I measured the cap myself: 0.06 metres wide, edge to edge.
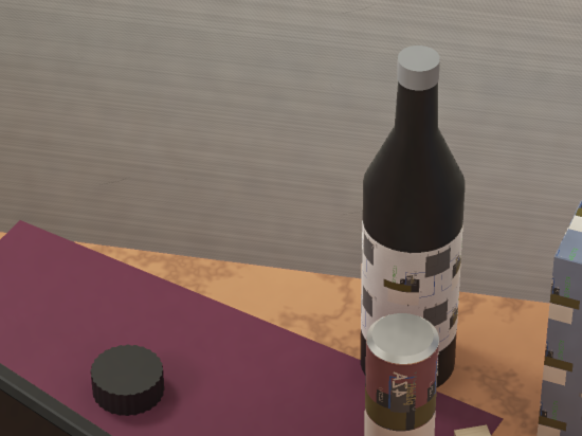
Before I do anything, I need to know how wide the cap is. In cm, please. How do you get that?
Physical span ≈ 6.0 cm (given)
No estimate is needed, so the answer is 6.0 cm.
